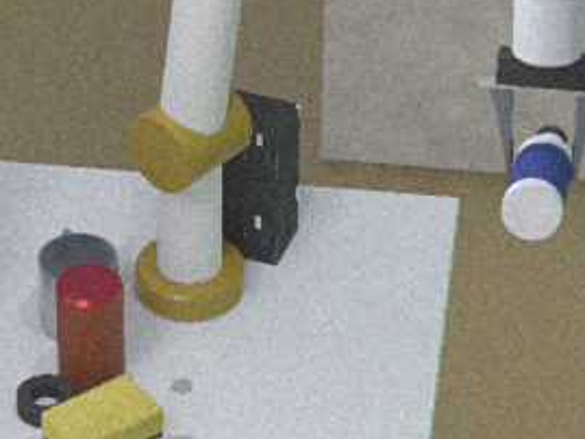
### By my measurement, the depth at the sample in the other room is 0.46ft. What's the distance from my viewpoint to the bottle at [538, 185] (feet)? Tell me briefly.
Maybe 11ft.

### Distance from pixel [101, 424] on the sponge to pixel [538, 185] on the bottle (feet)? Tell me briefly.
It's about 2ft.

